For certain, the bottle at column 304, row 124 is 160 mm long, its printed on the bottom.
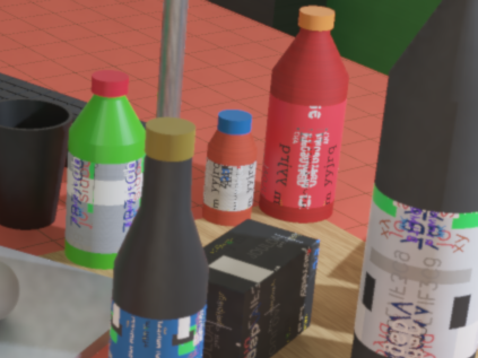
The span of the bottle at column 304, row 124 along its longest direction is 160 mm.
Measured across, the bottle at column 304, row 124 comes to 56 mm.
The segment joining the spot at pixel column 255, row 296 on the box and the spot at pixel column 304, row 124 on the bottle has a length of 242 mm.
